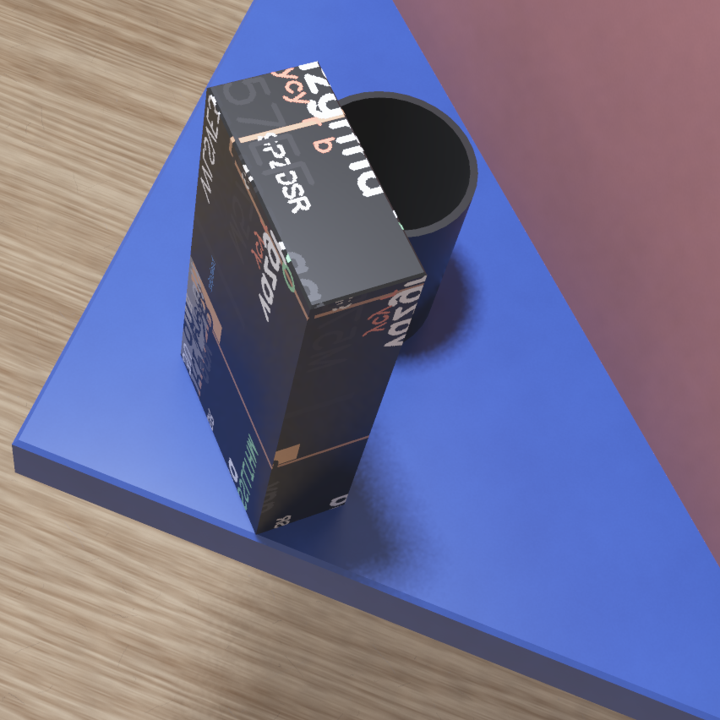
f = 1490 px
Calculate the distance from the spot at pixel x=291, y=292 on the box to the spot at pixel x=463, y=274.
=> Roughly 9 in.
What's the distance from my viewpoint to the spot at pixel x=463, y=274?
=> Roughly 25 in.
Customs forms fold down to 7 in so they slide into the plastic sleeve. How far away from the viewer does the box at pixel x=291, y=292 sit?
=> Roughly 17 in.
